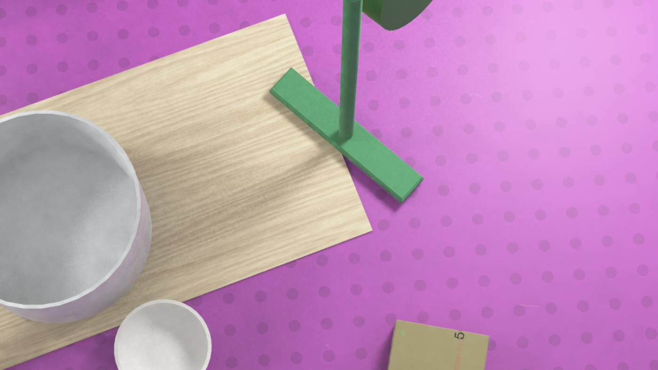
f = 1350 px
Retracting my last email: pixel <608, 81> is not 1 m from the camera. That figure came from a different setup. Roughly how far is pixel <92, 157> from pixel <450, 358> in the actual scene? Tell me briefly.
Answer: Close to 0.369 m.
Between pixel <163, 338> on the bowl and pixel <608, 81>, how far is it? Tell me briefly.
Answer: Approximately 0.471 m.
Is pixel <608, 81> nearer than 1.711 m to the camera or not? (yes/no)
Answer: yes
